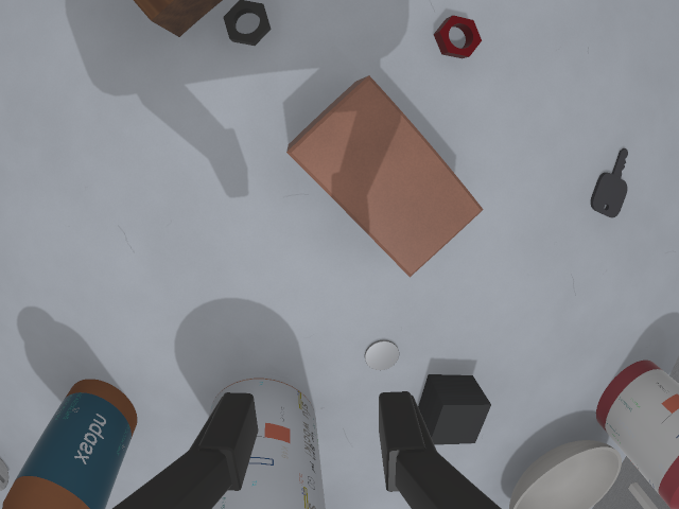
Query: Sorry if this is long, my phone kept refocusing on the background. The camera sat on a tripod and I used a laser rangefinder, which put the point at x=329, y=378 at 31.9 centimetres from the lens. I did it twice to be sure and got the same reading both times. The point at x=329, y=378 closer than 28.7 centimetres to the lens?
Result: no
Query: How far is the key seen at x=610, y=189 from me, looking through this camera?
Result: 28.7 centimetres
